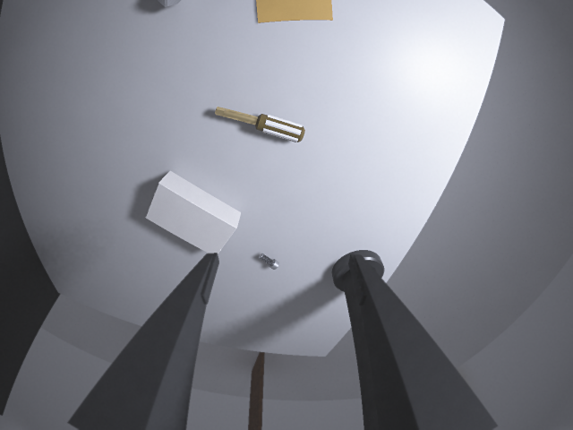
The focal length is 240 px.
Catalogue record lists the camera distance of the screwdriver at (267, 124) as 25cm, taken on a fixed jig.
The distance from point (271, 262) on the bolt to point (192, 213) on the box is 15cm.
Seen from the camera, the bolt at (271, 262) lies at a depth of 38cm.
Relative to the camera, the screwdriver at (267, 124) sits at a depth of 25cm.
